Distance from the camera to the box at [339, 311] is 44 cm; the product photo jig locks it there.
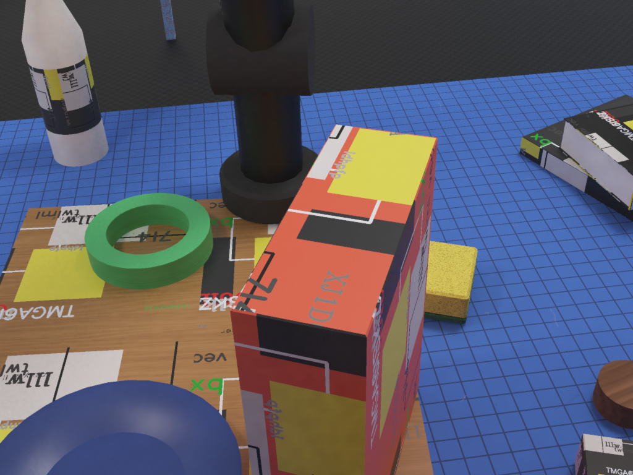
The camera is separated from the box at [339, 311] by 44 cm.
